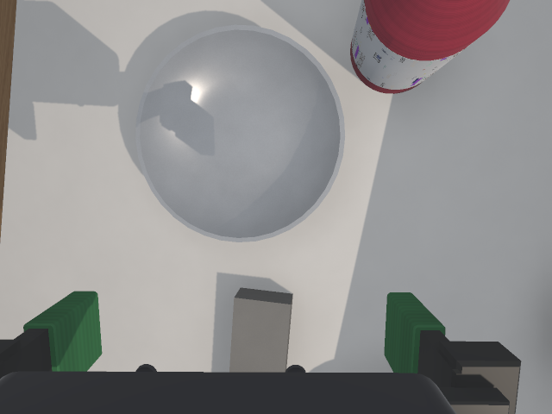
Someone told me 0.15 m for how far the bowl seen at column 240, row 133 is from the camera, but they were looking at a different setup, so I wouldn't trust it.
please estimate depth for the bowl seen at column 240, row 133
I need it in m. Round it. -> 0.26
